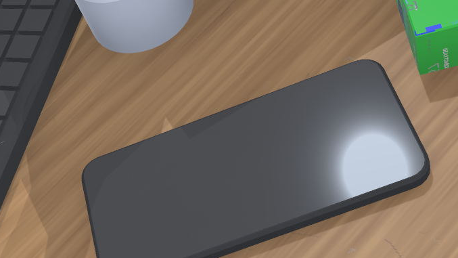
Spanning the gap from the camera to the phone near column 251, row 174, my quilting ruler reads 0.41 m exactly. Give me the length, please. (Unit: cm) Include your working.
Distance = 41.0 cm (your figure)
Opposite edges: (91, 229), (407, 116)
Size in pixels = √((407 − 91)² + (229 − 116)²) = 336 px
Focal length ≈ 900 px
True size = distance × size in pixels ÷ focal length = 41.0 × 336 ÷ 900 = 15.3 cm
